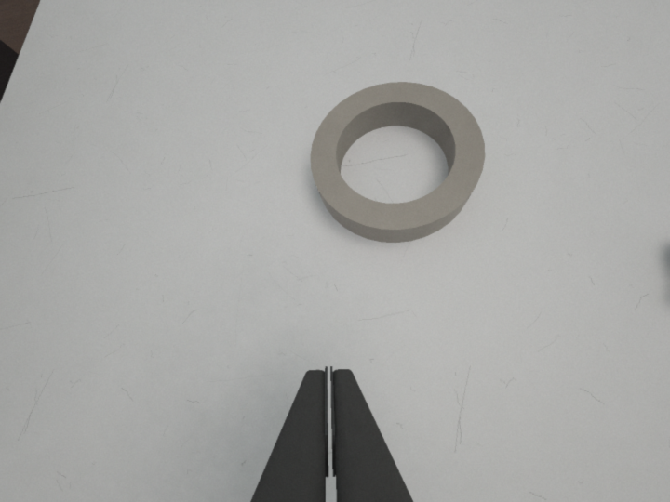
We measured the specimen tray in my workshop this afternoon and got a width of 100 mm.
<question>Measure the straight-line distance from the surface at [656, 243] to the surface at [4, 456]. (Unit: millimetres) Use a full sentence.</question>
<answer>A straight line from the surface at [656, 243] to the surface at [4, 456] would be 428 mm long.</answer>
